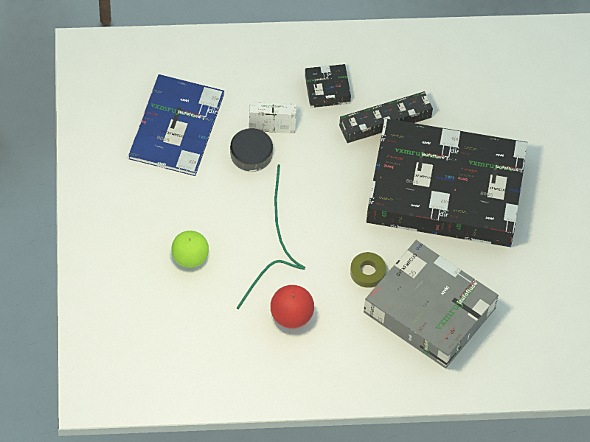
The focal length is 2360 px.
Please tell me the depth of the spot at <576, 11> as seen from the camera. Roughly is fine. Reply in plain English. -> The spot at <576, 11> is at a depth of 5.9 m.
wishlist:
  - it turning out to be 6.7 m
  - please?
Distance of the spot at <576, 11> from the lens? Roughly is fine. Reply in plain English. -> Measured from the camera, the spot at <576, 11> is 5.9 m away.
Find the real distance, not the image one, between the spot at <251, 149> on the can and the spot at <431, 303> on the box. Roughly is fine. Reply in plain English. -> In the real scene, the spot at <251, 149> on the can and the spot at <431, 303> on the box are separated by 0.5 m, point to point.
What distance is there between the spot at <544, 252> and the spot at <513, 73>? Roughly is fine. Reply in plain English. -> From the spot at <544, 252> to the spot at <513, 73> it is 0.4 m.
